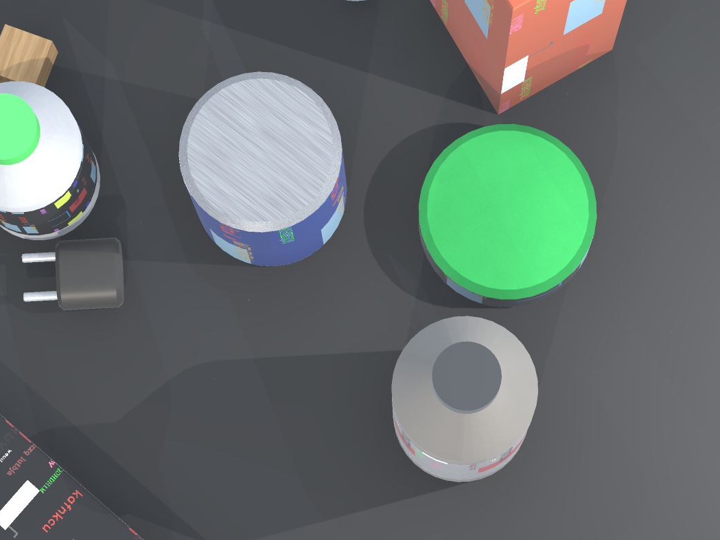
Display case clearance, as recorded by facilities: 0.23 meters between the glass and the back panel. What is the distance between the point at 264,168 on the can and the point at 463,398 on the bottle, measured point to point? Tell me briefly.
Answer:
The distance is about 0.15 meters.
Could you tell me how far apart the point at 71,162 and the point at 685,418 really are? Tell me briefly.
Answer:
They're about 0.32 meters apart.
